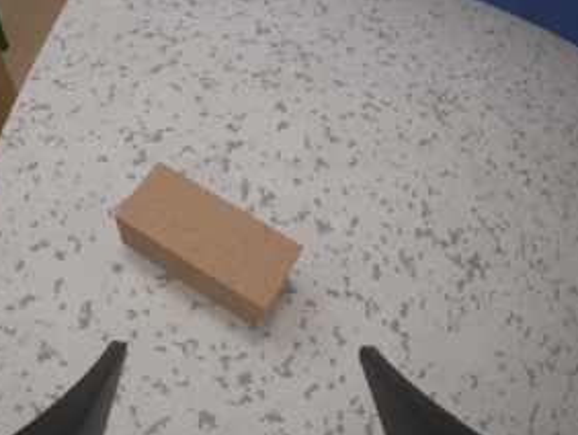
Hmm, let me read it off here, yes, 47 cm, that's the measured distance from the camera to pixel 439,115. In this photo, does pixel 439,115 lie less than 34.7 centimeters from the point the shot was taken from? no
